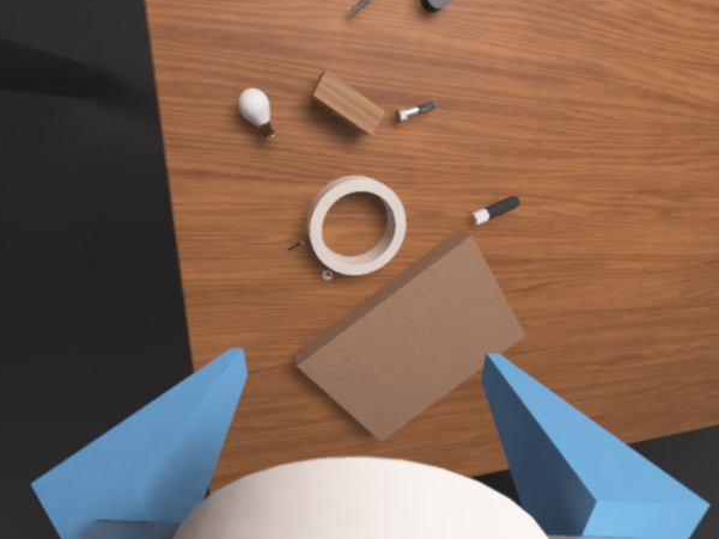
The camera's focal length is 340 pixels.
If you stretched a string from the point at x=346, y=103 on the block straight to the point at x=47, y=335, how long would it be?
1.327 m
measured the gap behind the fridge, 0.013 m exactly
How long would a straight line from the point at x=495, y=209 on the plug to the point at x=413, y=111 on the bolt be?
0.144 m
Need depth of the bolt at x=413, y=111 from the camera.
0.323 m
